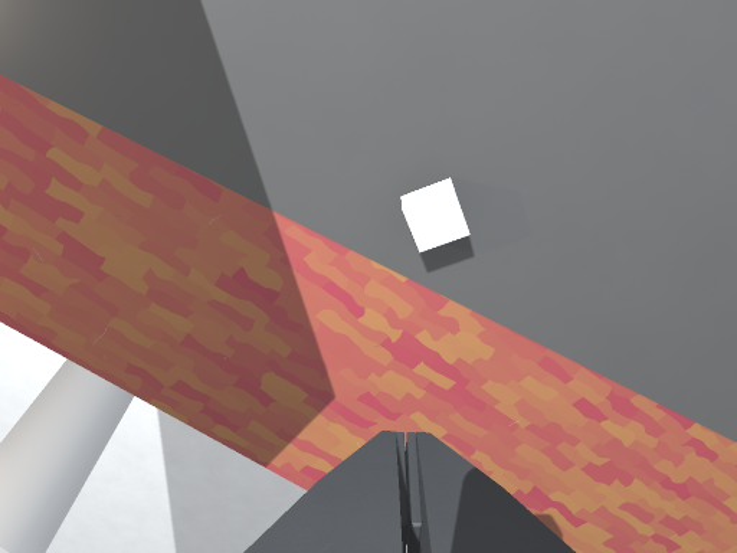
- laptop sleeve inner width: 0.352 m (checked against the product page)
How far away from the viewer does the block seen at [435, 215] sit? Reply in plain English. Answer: 0.314 m from the camera.
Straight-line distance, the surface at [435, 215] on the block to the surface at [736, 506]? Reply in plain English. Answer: Straight line: 0.359 m.
